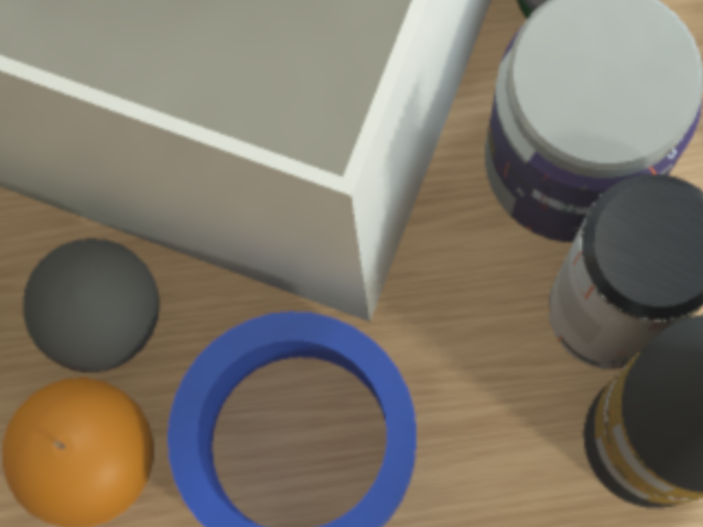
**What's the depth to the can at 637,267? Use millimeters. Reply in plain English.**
Maybe 511 mm.

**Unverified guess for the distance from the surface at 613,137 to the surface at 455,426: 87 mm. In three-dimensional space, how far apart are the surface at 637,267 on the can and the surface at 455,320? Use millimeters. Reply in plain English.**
Roughly 147 mm in a straight line.

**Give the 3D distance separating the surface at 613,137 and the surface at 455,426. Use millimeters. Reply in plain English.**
I get 160 mm.

